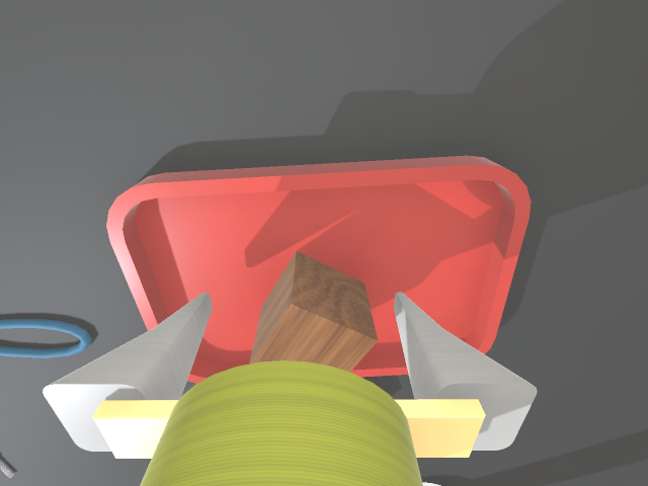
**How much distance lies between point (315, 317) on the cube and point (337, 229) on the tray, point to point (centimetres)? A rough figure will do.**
approximately 5cm

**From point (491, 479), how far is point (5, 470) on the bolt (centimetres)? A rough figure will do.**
approximately 39cm

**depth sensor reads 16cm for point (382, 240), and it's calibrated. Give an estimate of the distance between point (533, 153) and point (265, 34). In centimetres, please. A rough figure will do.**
approximately 12cm

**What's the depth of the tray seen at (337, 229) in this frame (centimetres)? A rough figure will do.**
approximately 16cm

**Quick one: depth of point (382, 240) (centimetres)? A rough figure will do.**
16cm

